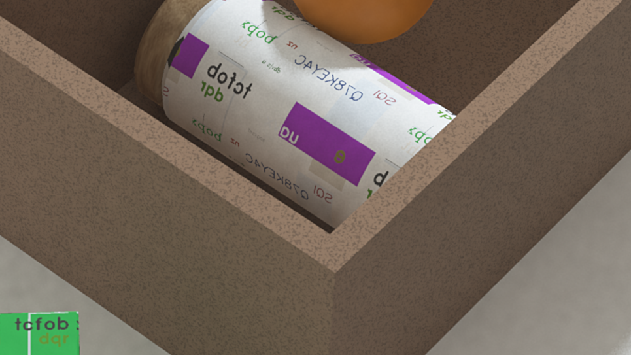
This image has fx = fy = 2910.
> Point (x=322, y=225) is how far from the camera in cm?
I'd say 122 cm.
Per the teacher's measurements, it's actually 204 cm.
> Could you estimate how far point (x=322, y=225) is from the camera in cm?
The answer is 204 cm.
